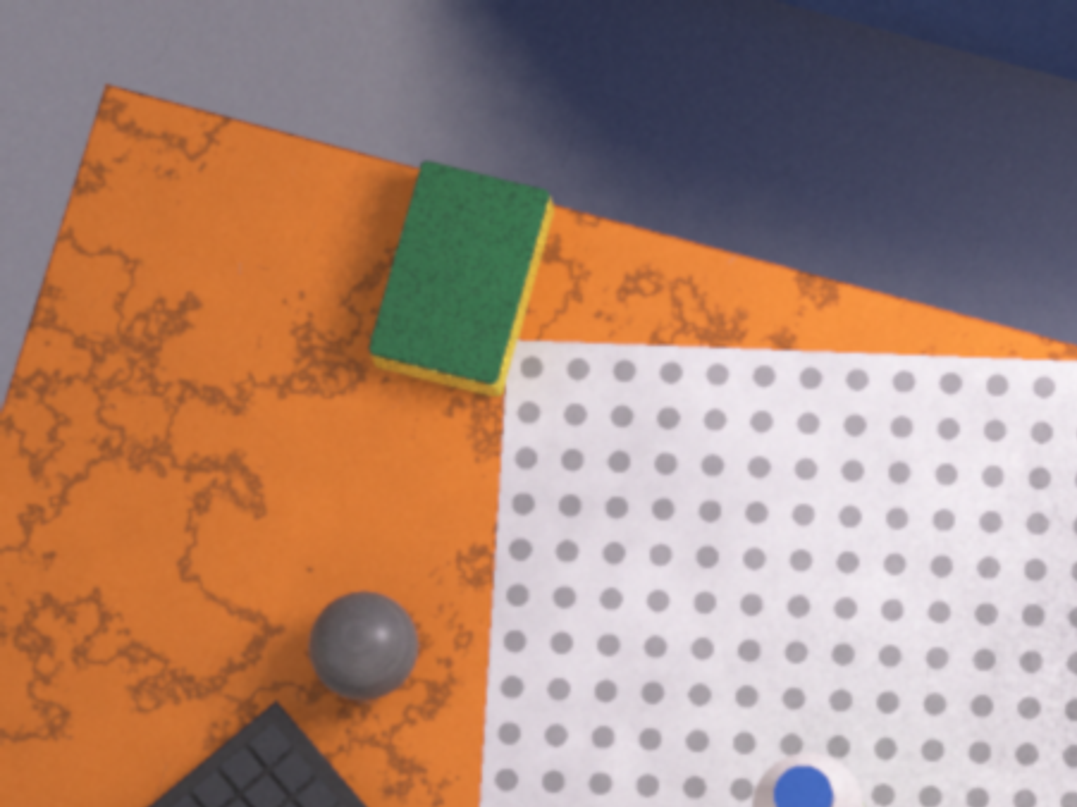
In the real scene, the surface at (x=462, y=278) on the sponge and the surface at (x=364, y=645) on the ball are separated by 0.21 m, point to point.
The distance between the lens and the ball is 3.9 m.
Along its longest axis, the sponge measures 0.11 m.
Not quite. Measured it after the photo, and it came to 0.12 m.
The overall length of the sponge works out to 0.12 m.
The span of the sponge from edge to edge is 0.08 m.
